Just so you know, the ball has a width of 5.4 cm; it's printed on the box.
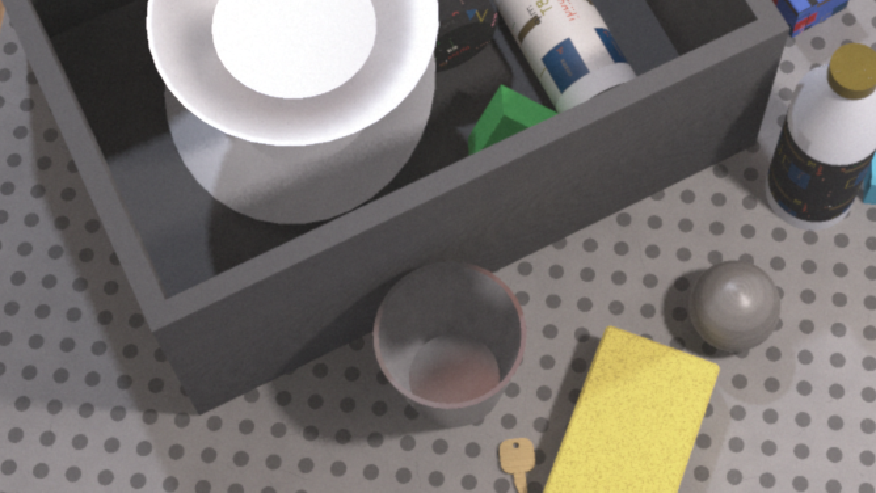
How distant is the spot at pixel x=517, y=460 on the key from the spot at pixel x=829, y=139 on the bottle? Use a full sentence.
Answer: The direct distance between the spot at pixel x=829, y=139 on the bottle and the spot at pixel x=517, y=460 on the key works out to 26.9 cm.
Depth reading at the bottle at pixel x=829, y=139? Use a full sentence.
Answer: The distance between the lens and the bottle at pixel x=829, y=139 is 107.9 cm.
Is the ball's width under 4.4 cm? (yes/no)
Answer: No.
